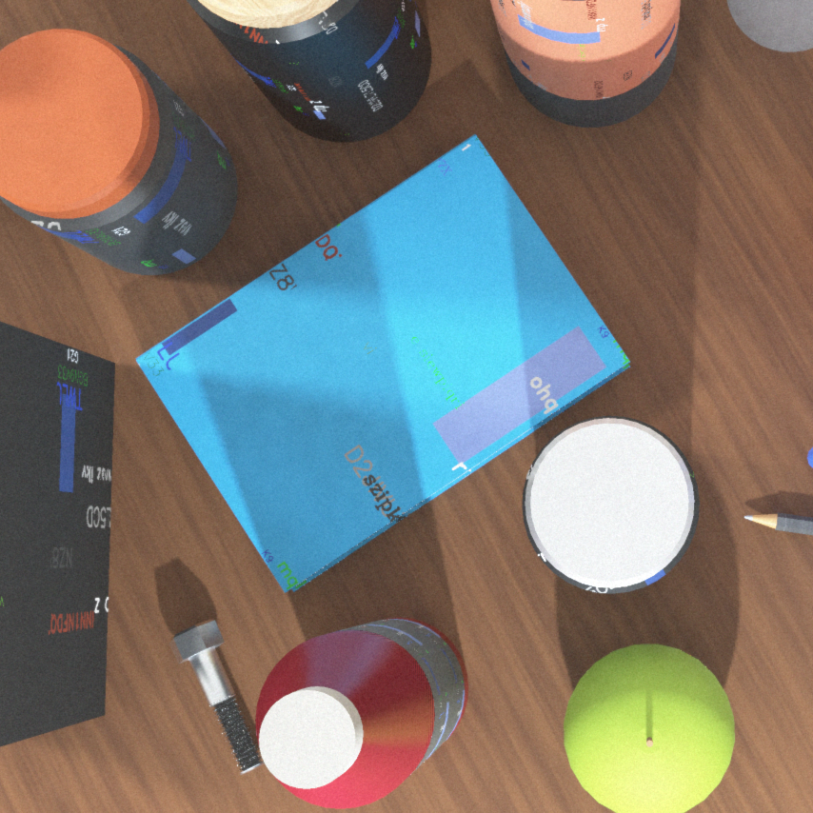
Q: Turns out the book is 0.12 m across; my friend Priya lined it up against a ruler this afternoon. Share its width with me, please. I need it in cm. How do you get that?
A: Physical size = 12.0 cm (your figure)
So the width is 12.0 cm.
